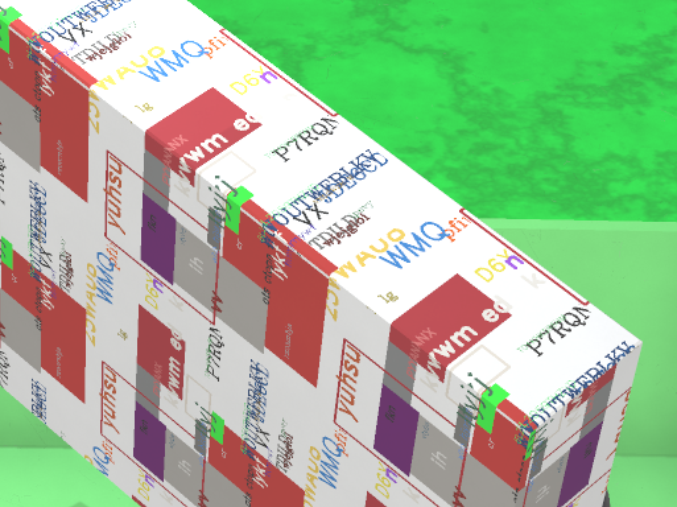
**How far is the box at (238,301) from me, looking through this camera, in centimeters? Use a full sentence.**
Along the camera's viewing axis, the box at (238,301) is 88 cm out.

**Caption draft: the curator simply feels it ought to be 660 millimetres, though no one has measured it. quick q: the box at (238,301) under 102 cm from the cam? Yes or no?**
yes

